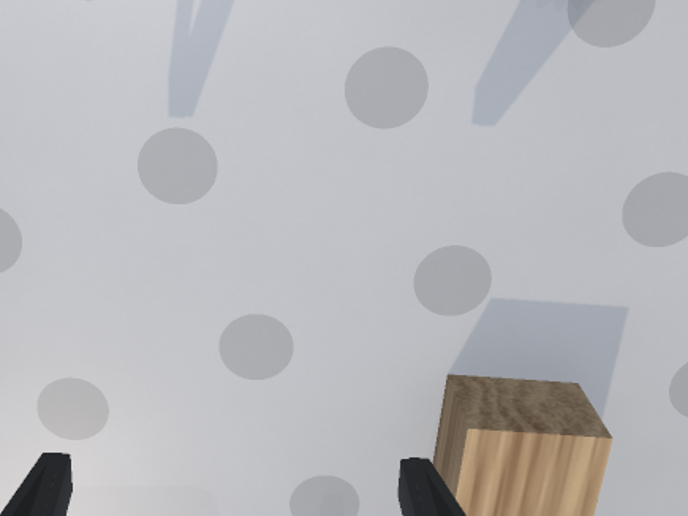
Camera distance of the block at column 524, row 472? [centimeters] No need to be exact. 17 centimeters
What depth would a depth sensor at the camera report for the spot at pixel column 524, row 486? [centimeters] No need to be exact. 17 centimeters
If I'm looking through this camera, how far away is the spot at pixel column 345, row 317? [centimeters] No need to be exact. 18 centimeters
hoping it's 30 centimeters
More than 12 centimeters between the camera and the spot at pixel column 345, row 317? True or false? true
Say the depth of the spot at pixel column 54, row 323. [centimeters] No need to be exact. 17 centimeters
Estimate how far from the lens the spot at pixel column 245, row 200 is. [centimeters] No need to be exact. 17 centimeters
